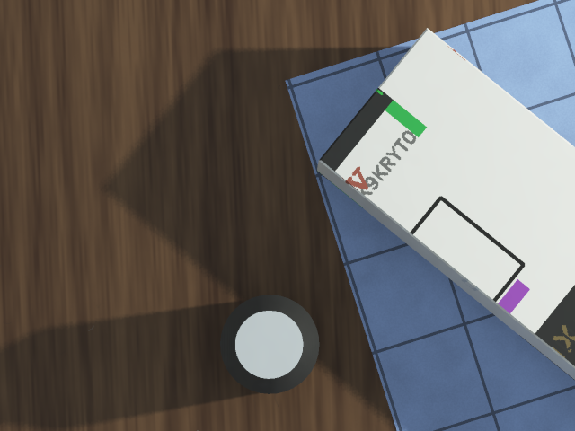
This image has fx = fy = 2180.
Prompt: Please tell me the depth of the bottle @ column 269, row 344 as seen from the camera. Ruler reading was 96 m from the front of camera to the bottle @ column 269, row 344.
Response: I think there's been a mix-up: it looks like 96 centimetres, not 96 m.

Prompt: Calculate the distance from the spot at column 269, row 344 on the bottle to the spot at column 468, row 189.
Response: 11.7 centimetres.

